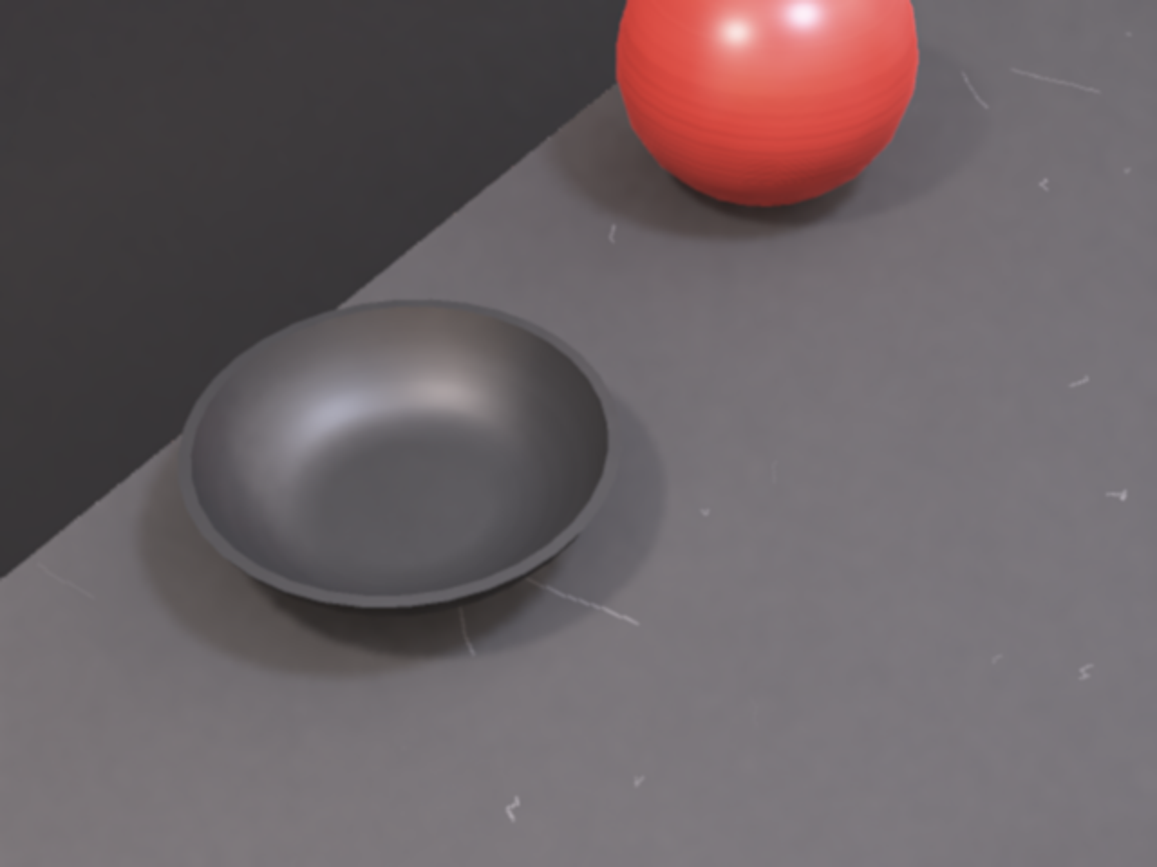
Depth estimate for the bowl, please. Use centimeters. 42.7 centimeters
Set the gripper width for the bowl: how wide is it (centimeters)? 10.1 centimeters
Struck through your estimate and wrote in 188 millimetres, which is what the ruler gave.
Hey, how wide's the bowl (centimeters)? 18.8 centimeters
